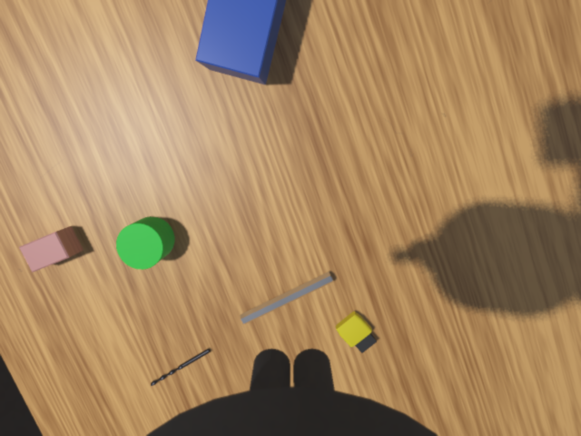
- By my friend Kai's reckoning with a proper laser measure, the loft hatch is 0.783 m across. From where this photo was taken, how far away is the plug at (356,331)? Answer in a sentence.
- The distance from the camera to the plug at (356,331) is 0.331 m.
